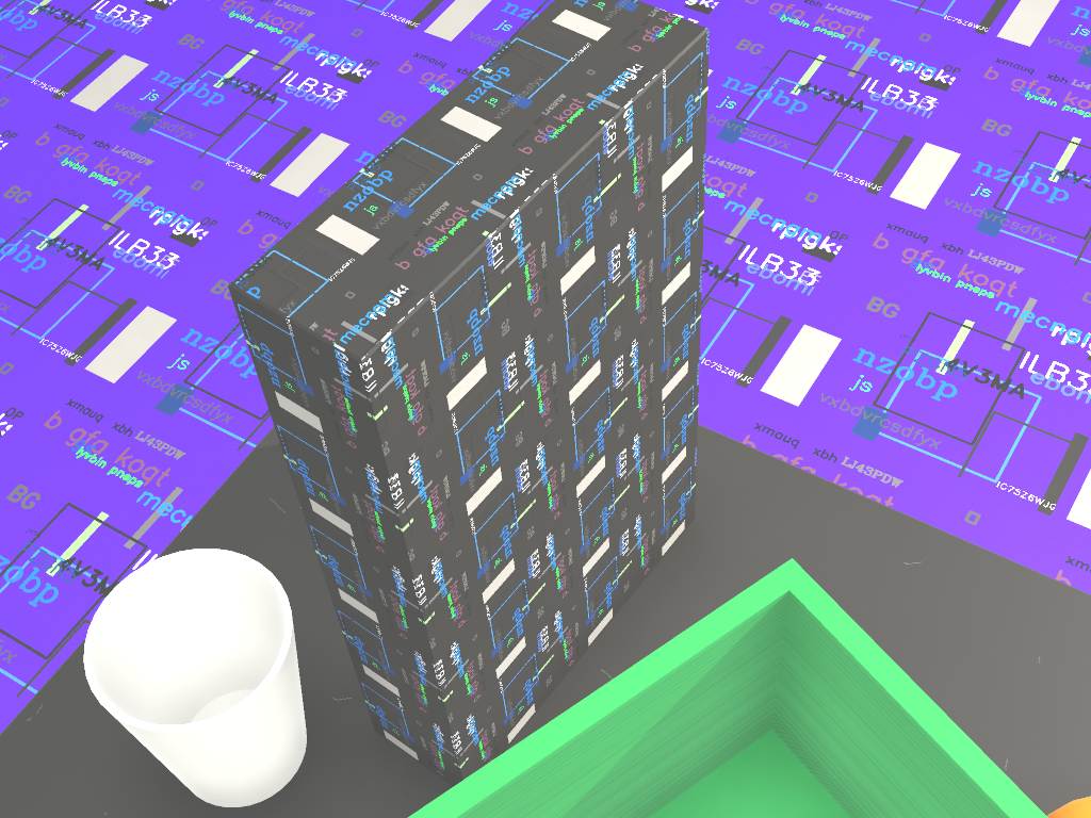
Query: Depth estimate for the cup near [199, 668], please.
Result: Roughly 0.672 meters.
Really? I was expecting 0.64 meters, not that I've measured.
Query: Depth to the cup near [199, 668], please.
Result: 0.672 meters or so.
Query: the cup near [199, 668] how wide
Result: It's about 0.079 meters across.
